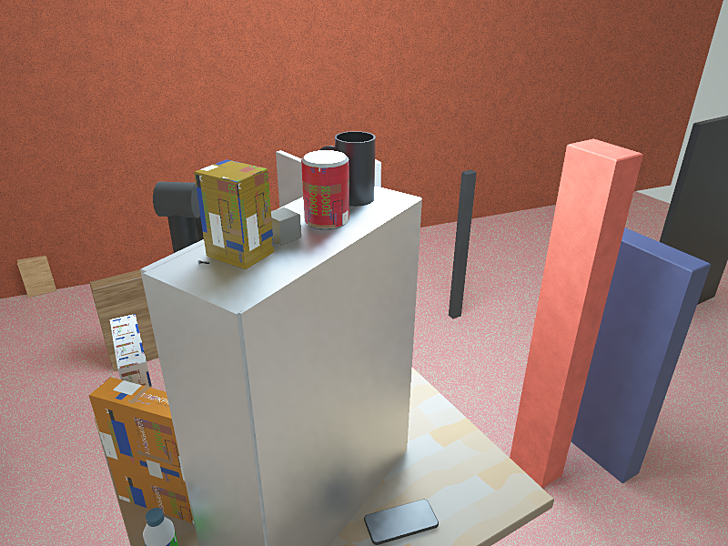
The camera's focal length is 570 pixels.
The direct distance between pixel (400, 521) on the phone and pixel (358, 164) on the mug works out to 72.4 centimetres.
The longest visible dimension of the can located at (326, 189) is 12.4 centimetres.
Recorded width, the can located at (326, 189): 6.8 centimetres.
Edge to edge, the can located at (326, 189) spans 6.8 centimetres.
